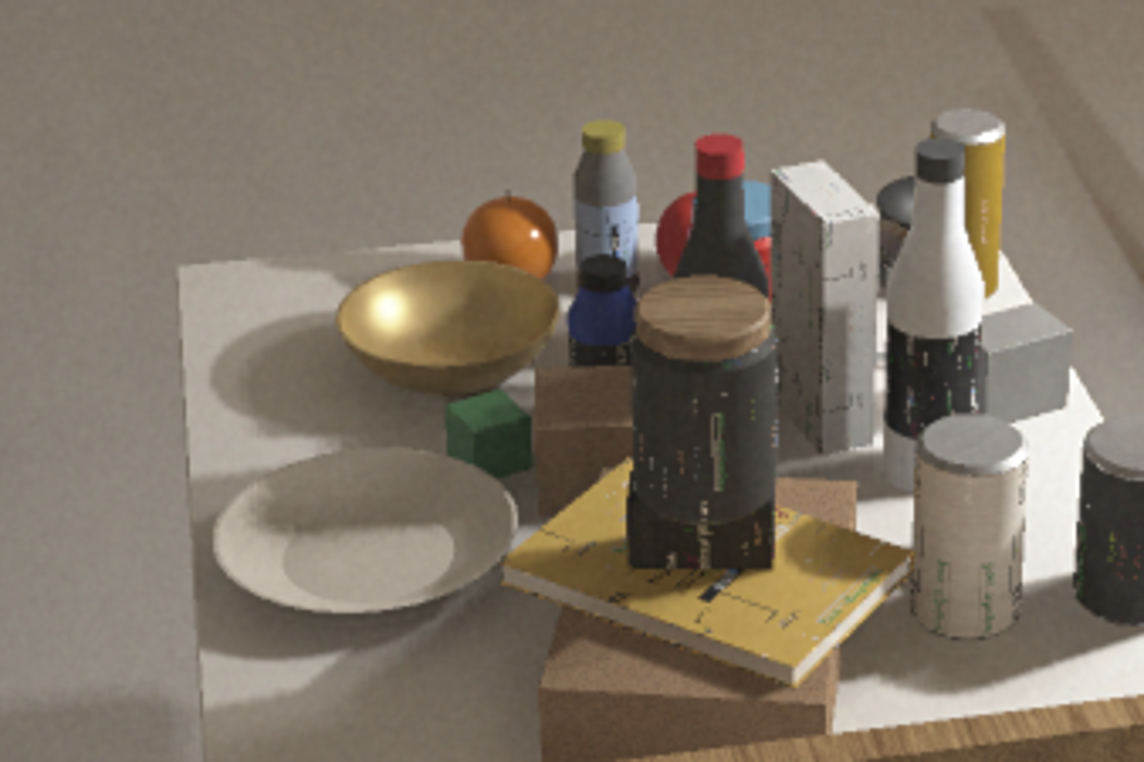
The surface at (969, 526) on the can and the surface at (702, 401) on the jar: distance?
0.2 metres.
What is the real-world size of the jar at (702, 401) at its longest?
0.13 metres.
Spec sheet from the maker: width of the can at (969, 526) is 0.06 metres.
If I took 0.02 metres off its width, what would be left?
0.04 metres.
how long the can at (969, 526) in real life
0.13 metres.
